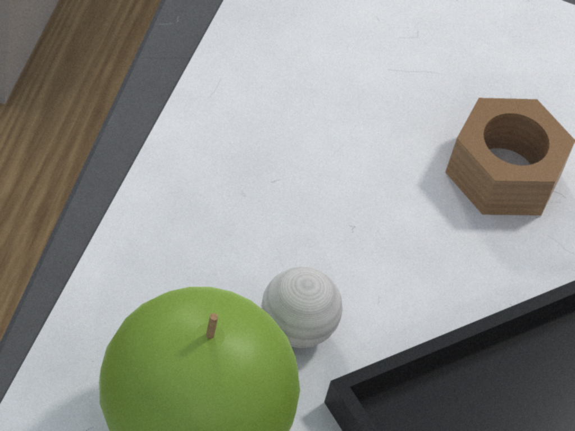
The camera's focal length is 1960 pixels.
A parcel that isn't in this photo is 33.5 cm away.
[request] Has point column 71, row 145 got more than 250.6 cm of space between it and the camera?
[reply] no
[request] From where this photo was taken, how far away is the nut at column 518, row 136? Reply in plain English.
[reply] The nut at column 518, row 136 is at a depth of 72.4 cm.
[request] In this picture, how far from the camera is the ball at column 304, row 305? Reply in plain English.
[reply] The distance from the camera to the ball at column 304, row 305 is 64.4 cm.
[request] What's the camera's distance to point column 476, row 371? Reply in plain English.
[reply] Point column 476, row 371 is at a depth of 66.5 cm.
